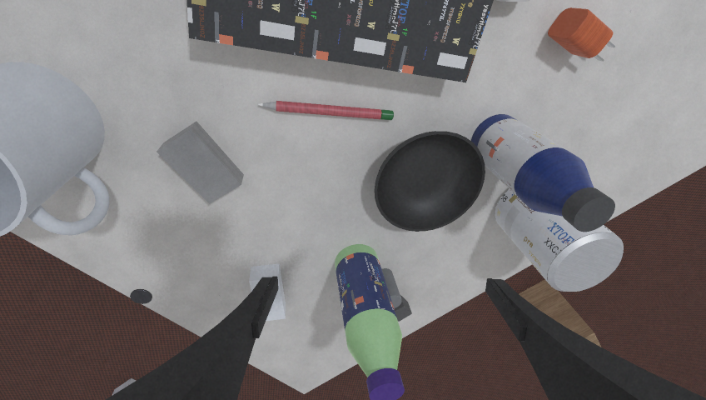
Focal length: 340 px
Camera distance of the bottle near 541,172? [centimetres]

Approximately 26.6 cm.

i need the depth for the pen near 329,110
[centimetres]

Approximately 31.1 cm.

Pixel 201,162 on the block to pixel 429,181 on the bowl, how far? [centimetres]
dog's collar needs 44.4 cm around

Approximately 22.7 cm.

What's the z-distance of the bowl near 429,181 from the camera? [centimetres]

Approximately 37.4 cm.

